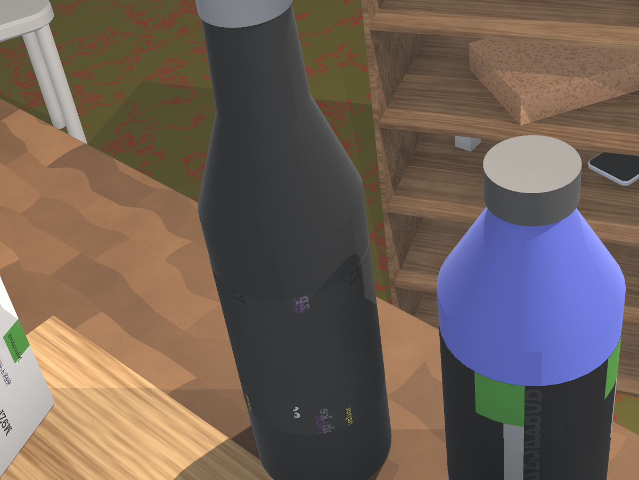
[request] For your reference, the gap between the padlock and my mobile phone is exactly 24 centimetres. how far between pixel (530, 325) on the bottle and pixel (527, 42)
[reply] The distance is about 117.1 centimetres.
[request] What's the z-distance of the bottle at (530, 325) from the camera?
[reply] The camera is 32.6 centimetres from the bottle at (530, 325).
